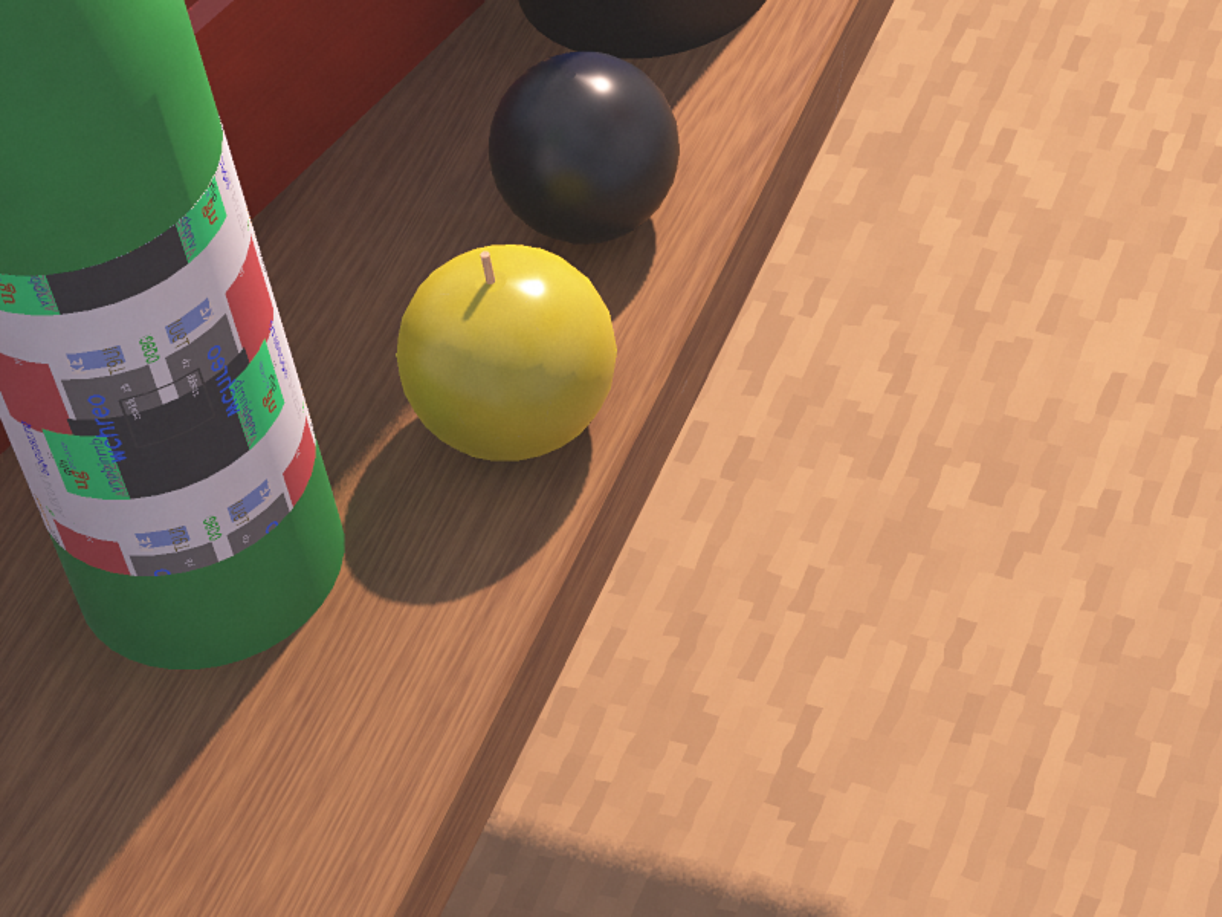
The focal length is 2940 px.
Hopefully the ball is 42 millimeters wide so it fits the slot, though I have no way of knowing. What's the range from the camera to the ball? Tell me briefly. The z-distance from the camera to the ball is 843 millimeters.
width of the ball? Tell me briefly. The width of the ball is 56 millimeters.
